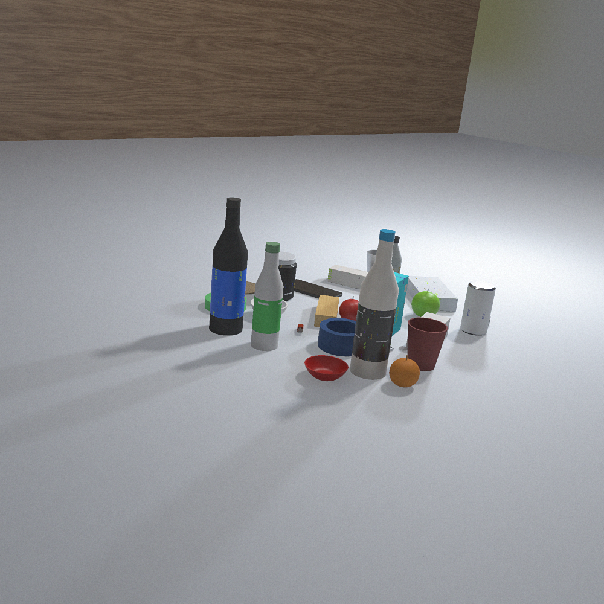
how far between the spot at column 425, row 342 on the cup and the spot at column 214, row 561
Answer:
Approximately 715 mm.
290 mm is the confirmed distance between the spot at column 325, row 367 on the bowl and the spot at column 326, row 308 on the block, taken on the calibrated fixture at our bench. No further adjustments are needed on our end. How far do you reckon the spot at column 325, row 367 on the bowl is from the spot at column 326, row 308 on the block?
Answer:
It comes to 290 mm.
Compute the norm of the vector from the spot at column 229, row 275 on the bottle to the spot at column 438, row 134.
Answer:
I get 5212 mm.
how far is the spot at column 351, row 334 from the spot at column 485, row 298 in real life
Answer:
It comes to 385 mm.
